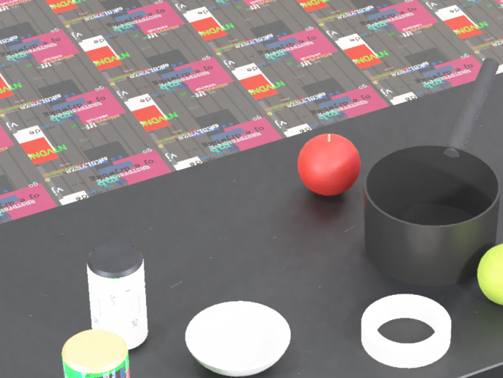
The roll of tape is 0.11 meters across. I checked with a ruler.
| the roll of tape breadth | 0.11 meters |
